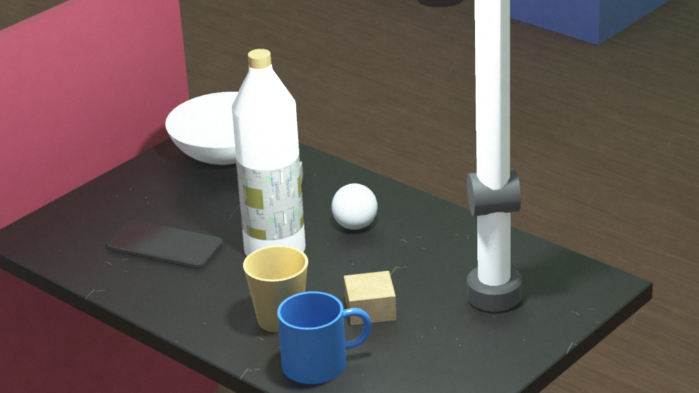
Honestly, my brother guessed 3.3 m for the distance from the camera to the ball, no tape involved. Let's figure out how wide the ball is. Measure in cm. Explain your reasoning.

Depth ≈ 248.4 cm
Edges: (338, 222), (370, 190)
Size in pixels = √((370 − 338)² + (222 − 190)²) = 45 px
Focal length ≈ 1720 px
Real size = depth × size in pixels ÷ focal length = 248.4 × 45 ÷ 1720 = 6.5 cm
